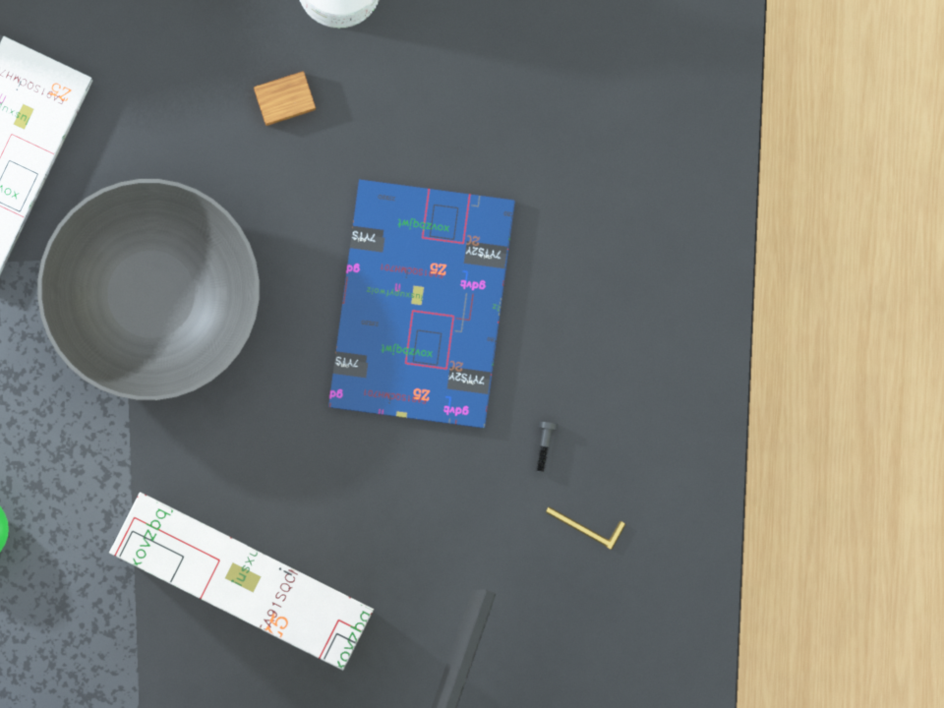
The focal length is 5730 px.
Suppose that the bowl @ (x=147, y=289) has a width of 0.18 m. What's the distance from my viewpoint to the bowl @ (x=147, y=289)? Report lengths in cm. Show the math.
Real size ≈ 18.0 cm (from the question)
Edge pixels: (38, 289), (258, 289)
Size in pixels = 258 - 38 = 220 px
Depth = focal length · real size / size in pixels = 5730 · 18.0 / 220 = 468.8 cm
